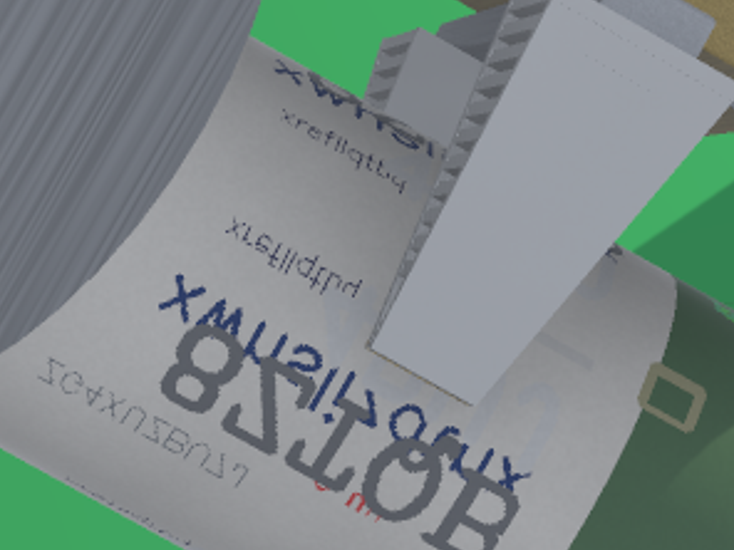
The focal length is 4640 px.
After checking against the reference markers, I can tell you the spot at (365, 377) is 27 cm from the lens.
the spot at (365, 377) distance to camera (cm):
27
